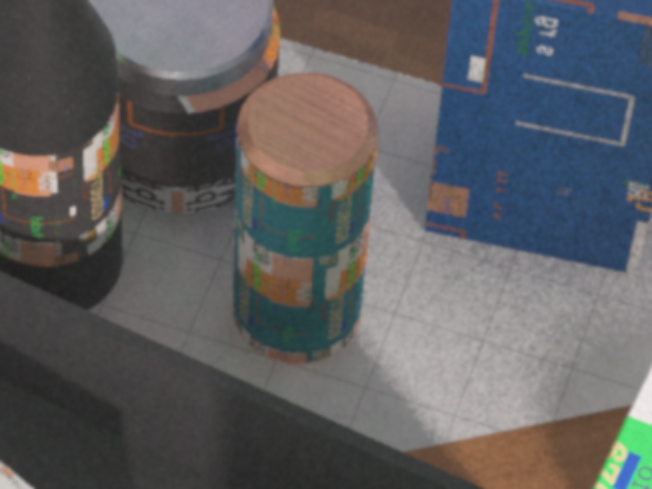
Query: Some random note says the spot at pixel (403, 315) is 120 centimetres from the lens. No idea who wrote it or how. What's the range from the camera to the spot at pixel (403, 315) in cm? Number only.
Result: 123.2
